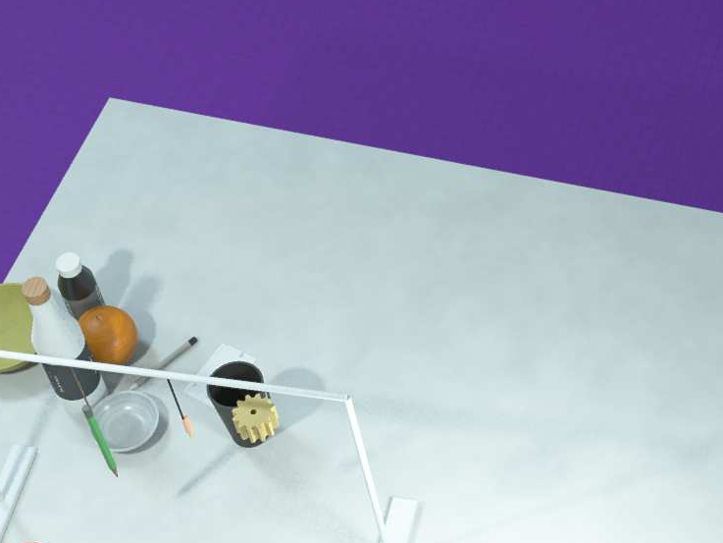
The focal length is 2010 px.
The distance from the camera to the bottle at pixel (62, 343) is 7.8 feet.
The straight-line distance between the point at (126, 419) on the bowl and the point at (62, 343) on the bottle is 0.5 feet.
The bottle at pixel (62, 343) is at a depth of 7.8 feet.
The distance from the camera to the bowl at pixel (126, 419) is 8.1 feet.
